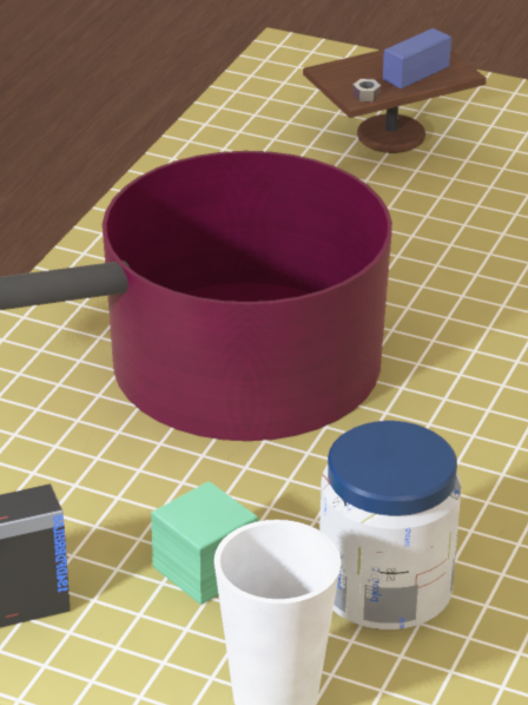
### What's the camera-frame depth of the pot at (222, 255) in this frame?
I'd estimate 154 centimetres.

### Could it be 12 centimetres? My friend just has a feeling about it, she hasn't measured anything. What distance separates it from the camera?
Depth: 154 centimetres.

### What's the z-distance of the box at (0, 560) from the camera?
122 centimetres, roughly.

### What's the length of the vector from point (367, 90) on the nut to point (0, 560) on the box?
~61 centimetres

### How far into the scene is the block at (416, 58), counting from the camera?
The depth is 168 centimetres.

